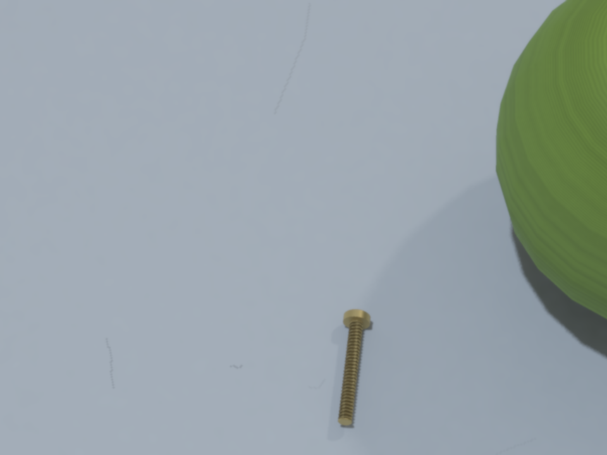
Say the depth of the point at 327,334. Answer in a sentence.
It's roughly 374 millimeters from the lens.
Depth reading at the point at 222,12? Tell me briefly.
About 419 millimeters from the camera.
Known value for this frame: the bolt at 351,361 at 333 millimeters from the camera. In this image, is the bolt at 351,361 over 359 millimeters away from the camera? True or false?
False
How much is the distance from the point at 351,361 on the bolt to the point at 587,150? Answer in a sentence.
It comes to 65 millimeters.
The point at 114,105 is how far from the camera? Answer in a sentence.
The depth is 369 millimeters.
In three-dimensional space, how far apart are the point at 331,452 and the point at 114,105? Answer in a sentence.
It comes to 90 millimeters.
